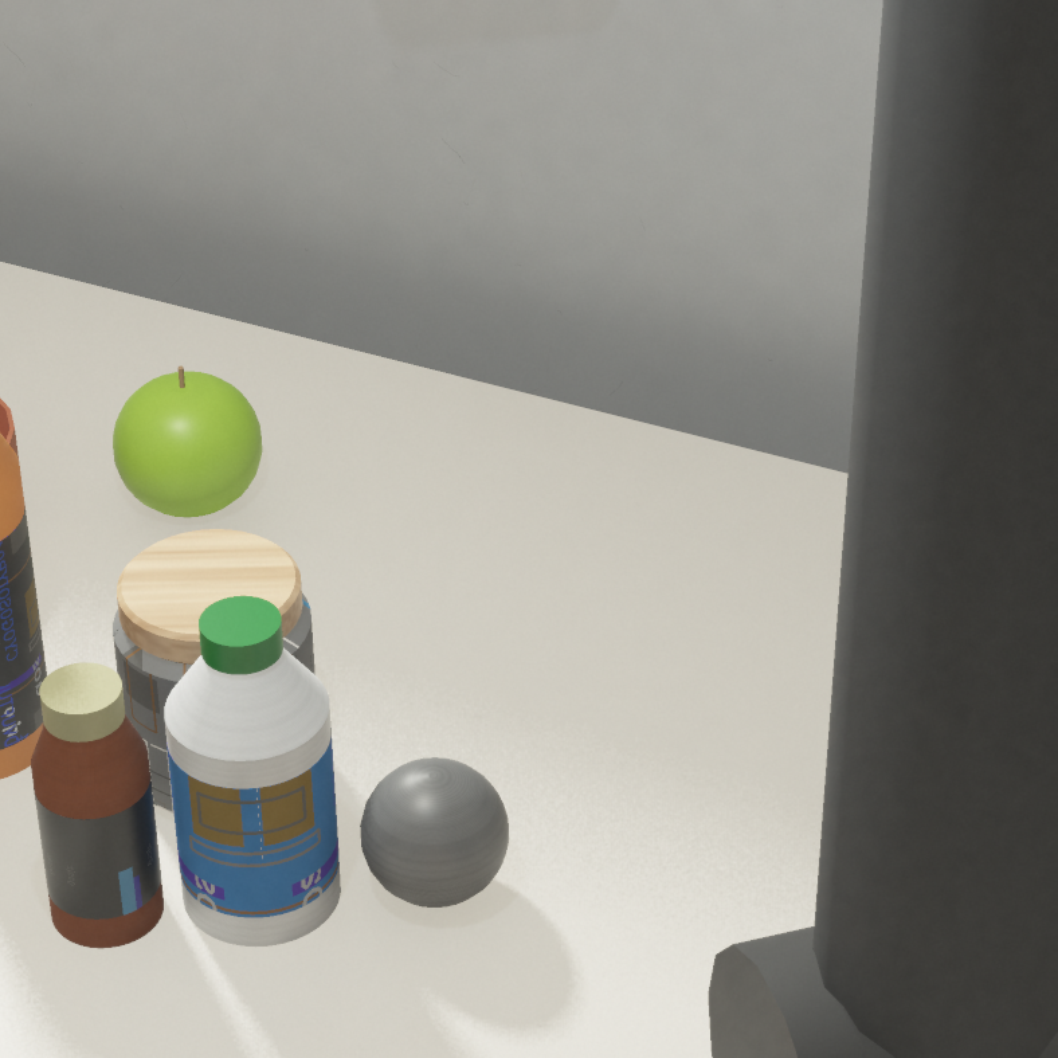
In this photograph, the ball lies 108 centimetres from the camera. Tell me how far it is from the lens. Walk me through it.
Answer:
Distance ≈ 108.0 cm (from the question)
No estimate is needed, so the answer is 108.0 cm.
